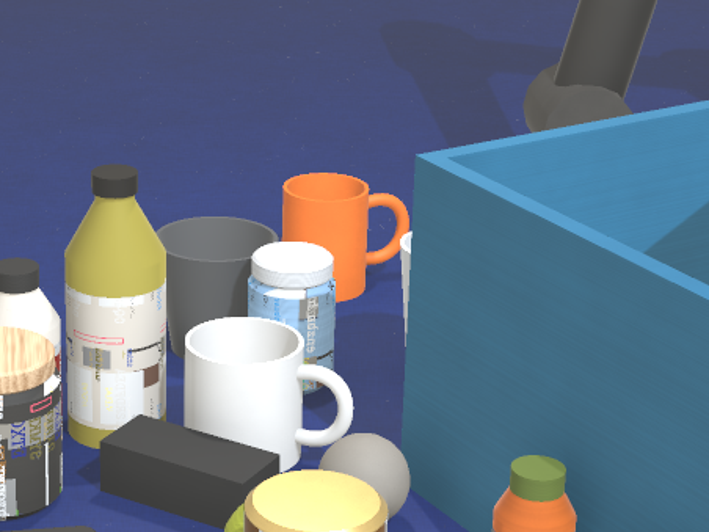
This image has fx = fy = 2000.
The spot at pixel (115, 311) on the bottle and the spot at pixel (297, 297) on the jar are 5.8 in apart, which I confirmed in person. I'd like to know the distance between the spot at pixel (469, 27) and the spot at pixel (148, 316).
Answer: 43.9 in
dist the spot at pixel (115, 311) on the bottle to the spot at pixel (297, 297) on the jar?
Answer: I get 5.8 in.
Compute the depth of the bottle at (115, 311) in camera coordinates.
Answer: The depth is 50.4 in.
